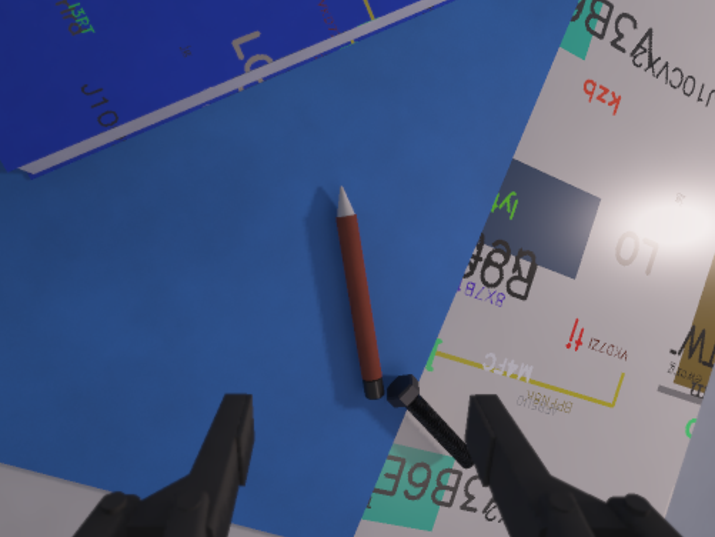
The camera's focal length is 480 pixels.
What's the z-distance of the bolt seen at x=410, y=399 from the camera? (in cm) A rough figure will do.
The camera is separated from the bolt seen at x=410, y=399 by 23 centimetres.
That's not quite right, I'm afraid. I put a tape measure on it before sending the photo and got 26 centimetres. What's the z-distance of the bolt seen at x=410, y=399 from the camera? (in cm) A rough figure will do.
Measured from the camera, the bolt seen at x=410, y=399 is 26 centimetres away.
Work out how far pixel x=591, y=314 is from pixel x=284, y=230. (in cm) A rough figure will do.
The 3D distance between pixel x=591, y=314 and pixel x=284, y=230 comes to 21 centimetres.
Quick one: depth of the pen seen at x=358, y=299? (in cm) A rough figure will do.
The distance between the lens and the pen seen at x=358, y=299 is 25 centimetres.
